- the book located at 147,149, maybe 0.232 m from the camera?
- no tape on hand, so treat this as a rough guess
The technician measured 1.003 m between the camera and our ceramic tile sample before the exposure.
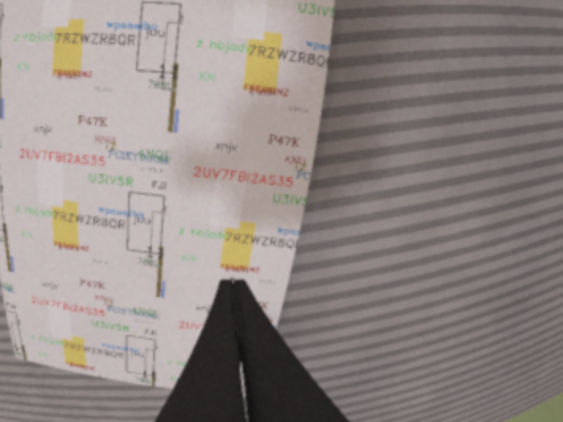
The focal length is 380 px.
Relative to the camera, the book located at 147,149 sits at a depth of 0.171 m.
